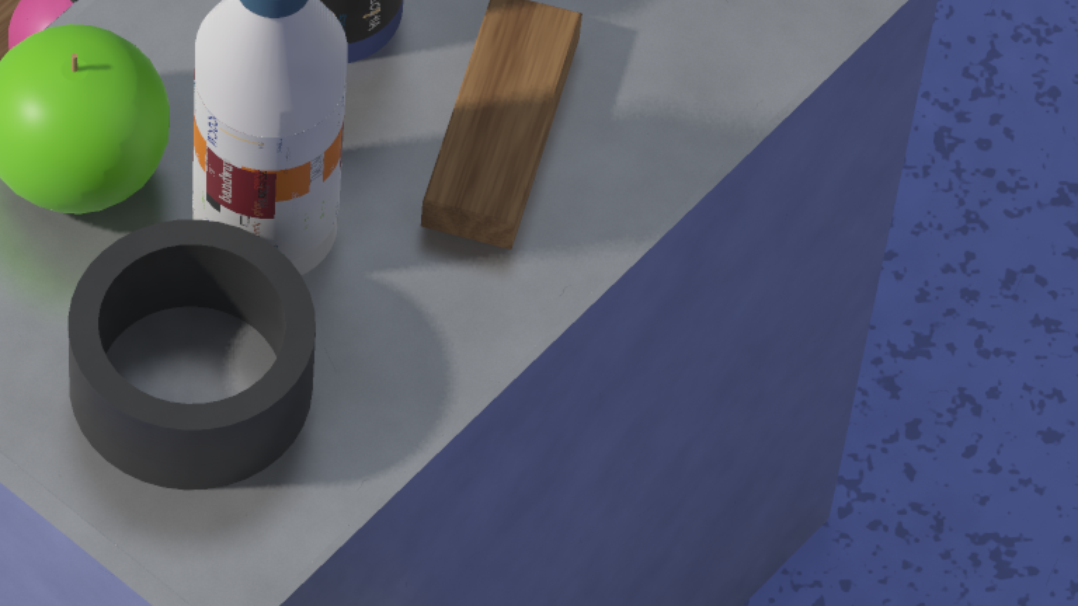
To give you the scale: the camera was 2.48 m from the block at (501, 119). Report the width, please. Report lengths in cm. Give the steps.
Distance from the camera ≈ 248.0 cm, as given
Opposite edges: (455, 104), (548, 135)
Apparent span = √((548 − 455)² + (135 − 104)²) = 98 px
Focal length ≈ 5610 px
Actual span = distance from the camera × apparent span / focal length = 248.0 × 98 / 5610 = 4.3 cm
